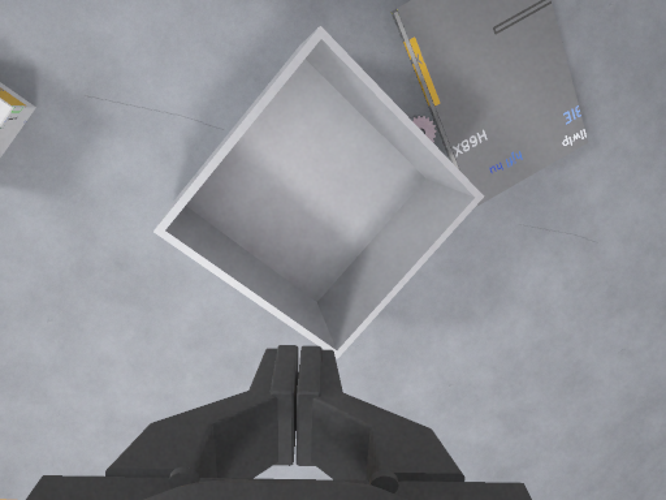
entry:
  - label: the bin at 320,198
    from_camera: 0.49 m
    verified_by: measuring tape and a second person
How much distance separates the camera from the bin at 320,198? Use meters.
0.49 m.

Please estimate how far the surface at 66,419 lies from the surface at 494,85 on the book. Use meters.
0.62 m.

